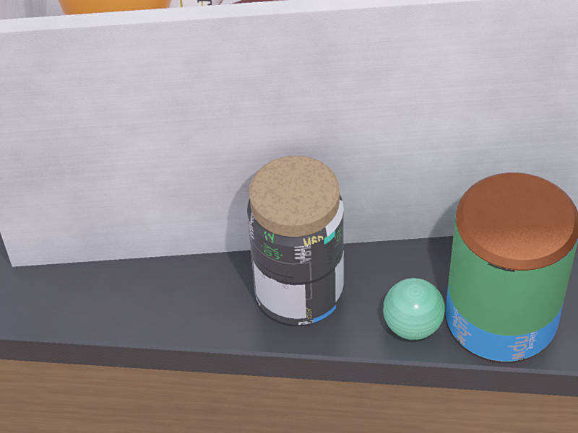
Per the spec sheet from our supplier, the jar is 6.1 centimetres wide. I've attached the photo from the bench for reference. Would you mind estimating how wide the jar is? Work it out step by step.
Physical size ≈ 6.1 cm (given)
There's nothing to calculate: the width is 6.1 cm.
